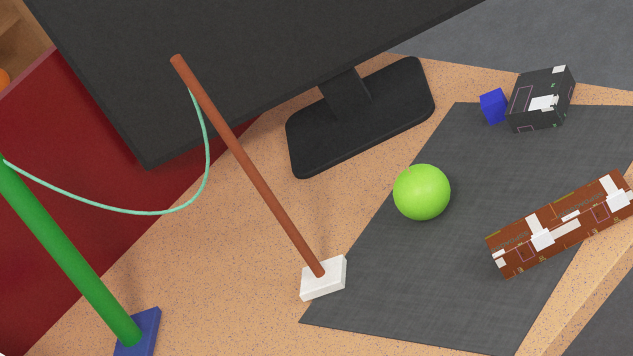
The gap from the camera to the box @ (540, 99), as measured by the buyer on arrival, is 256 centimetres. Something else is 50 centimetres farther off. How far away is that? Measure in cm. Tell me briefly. Going by the figure you gave, it's 306 centimetres.
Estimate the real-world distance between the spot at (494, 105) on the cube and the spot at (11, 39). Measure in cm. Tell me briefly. It comes to 276 centimetres.
